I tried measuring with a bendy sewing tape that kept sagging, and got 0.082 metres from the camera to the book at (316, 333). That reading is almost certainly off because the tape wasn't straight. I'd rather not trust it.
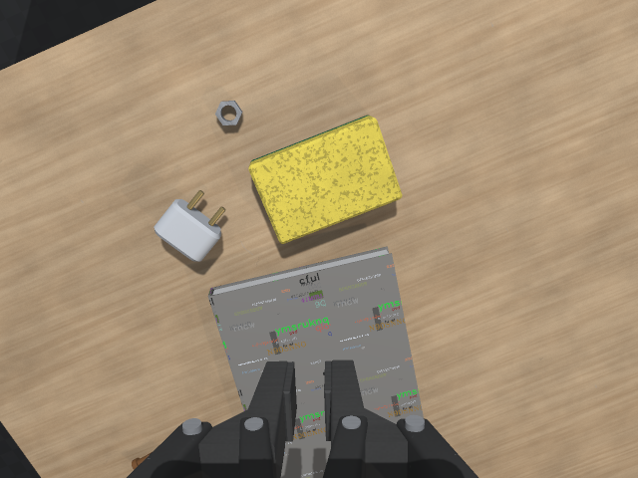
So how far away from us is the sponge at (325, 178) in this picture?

0.373 metres.

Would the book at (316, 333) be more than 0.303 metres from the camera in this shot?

Yep.

